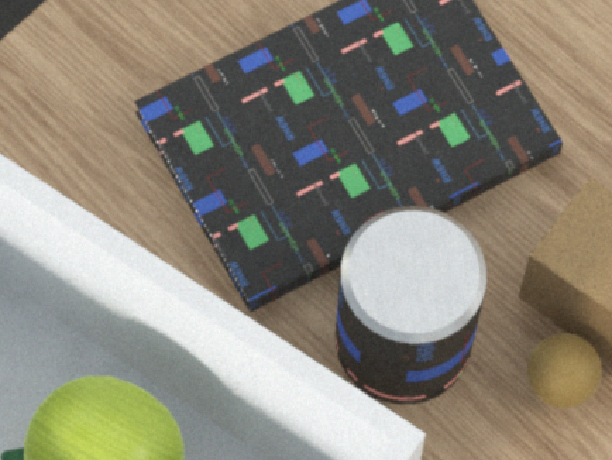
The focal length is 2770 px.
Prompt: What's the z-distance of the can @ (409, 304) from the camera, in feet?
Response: roughly 4.6 feet

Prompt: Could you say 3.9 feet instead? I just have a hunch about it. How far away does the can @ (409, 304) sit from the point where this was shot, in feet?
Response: roughly 4.6 feet

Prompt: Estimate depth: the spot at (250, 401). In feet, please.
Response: roughly 4.6 feet

